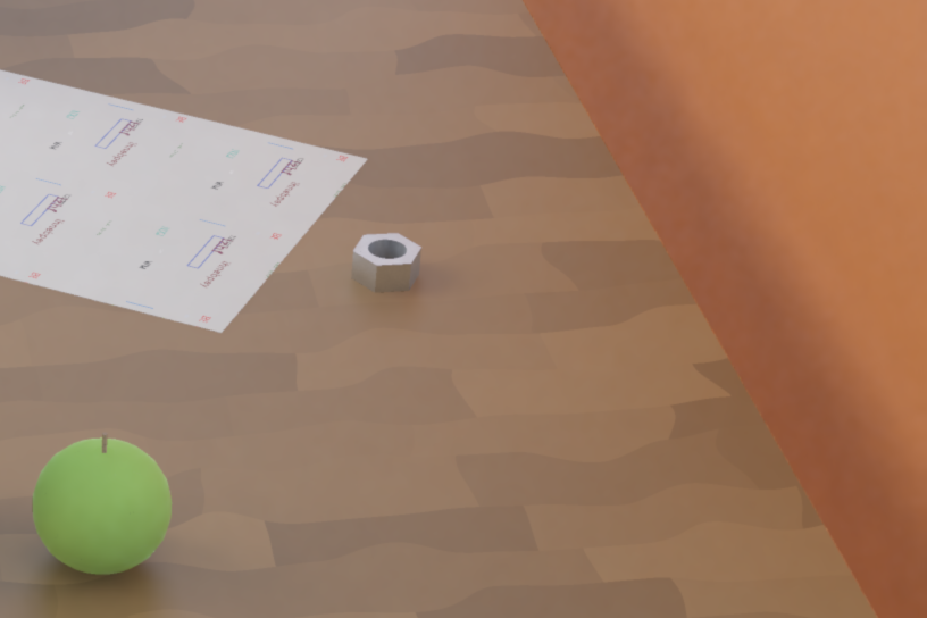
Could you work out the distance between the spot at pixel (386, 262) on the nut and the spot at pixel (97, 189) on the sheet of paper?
Roughly 0.18m in a straight line.
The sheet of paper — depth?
I'd say 2.37m.
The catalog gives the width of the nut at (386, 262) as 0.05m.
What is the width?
0.05m wide.
